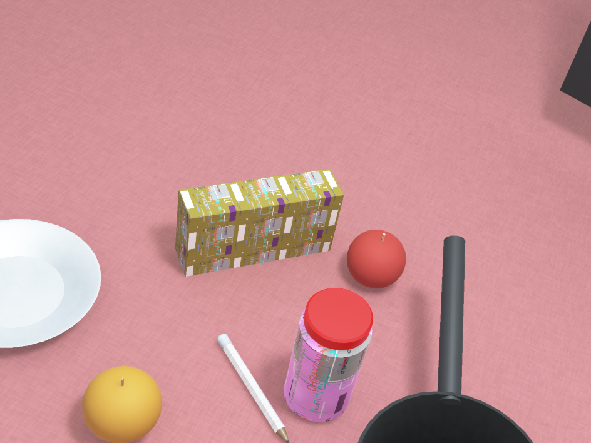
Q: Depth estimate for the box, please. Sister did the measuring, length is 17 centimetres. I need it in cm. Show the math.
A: Physical size = 17.0 cm (as stated)
Opposite edges: (175, 234), (339, 210)
Size in pixels = sqrt((339 - 175)^2 + (234 - 210)^2) = 166 px
Focal length: about 880 px
Depth = focal length * physical size / size in pixels = 880 * 17.0 / 166 = 90.1 cm
